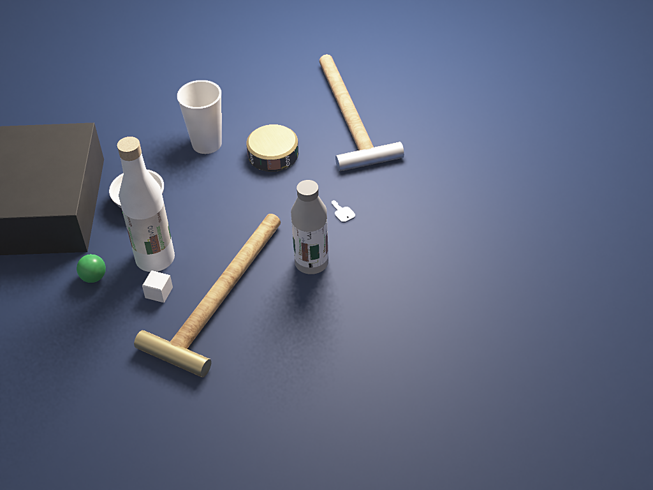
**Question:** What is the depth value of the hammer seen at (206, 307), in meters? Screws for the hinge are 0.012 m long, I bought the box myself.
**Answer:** 1.4 m

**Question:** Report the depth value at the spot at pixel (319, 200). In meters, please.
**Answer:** 1.4 m

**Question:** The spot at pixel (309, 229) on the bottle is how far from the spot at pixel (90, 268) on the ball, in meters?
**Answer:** 0.3 m

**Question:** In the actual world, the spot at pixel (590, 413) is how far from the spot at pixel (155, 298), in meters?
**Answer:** 0.6 m

